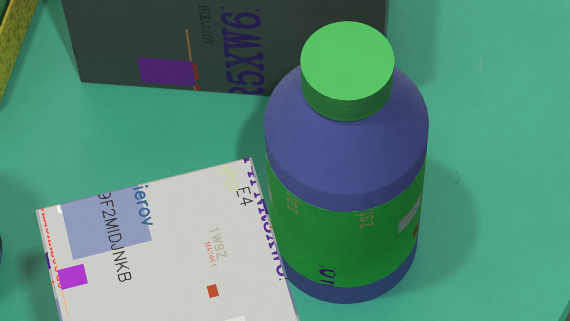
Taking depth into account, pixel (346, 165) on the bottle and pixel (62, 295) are 13 cm apart.
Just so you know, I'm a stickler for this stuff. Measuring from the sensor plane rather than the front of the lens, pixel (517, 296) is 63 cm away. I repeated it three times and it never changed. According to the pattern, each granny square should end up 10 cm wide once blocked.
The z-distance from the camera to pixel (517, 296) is 63 cm.
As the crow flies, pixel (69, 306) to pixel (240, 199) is 6 cm.
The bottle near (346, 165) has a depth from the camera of 55 cm.
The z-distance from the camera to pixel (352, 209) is 56 cm.
